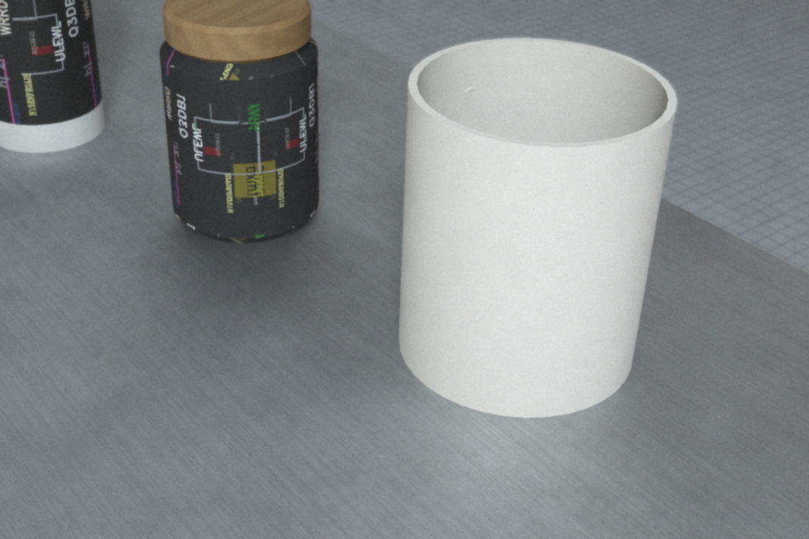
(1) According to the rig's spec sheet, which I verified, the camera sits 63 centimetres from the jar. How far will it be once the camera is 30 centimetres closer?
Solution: 33 centimetres
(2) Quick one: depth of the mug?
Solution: roughly 49.7 centimetres
